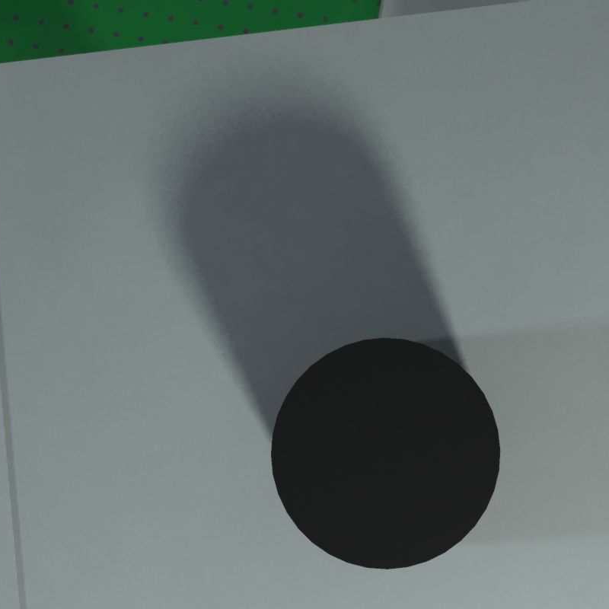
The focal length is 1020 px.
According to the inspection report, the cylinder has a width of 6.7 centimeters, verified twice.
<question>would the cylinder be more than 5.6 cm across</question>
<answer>yes</answer>
